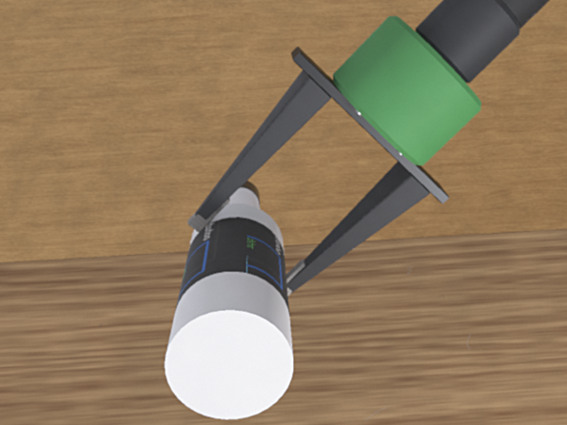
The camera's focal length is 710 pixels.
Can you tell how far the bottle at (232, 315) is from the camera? 324 millimetres
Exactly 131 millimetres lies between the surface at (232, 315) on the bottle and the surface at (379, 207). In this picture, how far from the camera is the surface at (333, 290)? 549 millimetres
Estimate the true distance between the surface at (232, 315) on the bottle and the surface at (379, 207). 131 millimetres
